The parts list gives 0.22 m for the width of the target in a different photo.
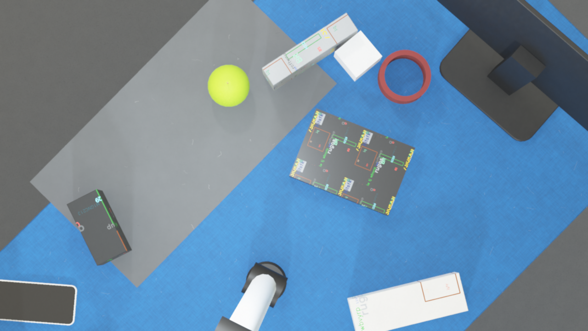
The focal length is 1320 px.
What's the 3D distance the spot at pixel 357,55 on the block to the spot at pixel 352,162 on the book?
About 0.19 m, straight-line.
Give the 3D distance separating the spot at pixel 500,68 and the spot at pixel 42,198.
Close to 1.45 m.
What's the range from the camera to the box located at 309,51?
It's about 2.37 m away.
